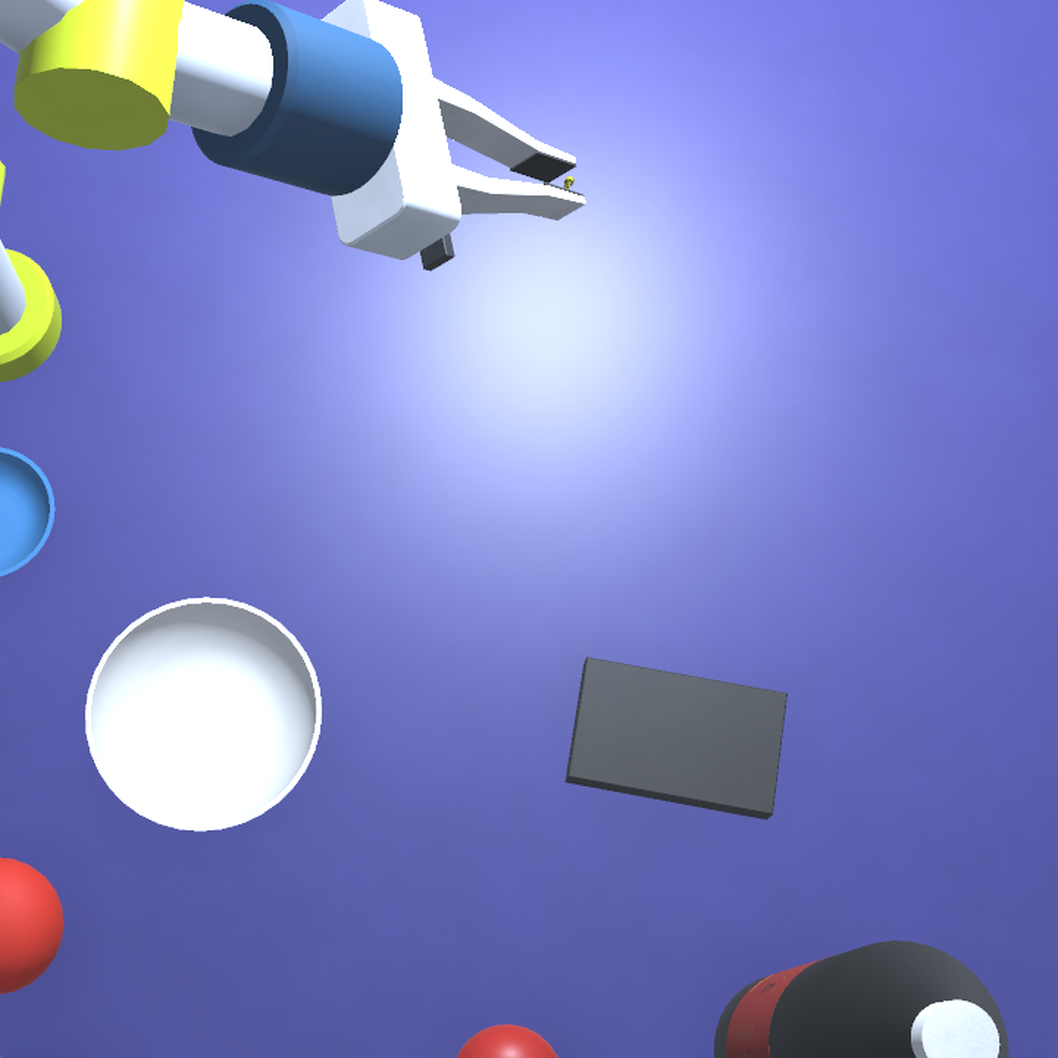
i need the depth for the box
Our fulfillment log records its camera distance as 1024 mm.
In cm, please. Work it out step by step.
Depth ≈ 102.4 cm (from the question)
Answer: 102.4 cm
